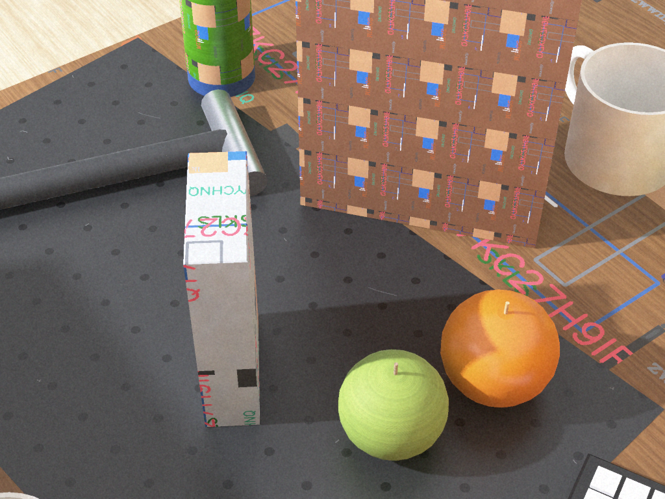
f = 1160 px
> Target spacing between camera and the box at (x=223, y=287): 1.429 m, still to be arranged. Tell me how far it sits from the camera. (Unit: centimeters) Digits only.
68.8
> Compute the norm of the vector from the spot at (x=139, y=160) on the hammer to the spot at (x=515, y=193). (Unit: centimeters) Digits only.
30.5
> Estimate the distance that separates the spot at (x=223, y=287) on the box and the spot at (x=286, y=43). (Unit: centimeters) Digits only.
45.8
